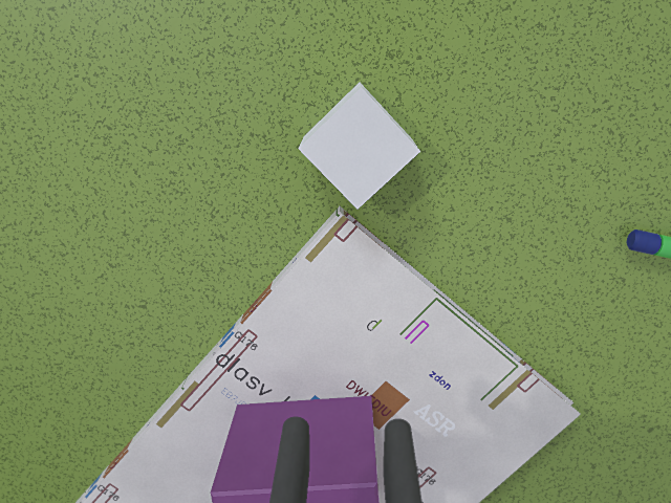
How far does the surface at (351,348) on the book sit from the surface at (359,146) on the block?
90 mm or so.

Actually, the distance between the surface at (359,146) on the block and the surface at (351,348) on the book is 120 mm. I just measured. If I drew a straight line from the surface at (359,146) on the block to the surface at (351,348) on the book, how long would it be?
You said it's 120 mm.

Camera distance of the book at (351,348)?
352 mm from the camera.

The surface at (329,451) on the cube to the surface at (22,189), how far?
215 mm

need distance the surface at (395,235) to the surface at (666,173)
It comes to 145 mm.

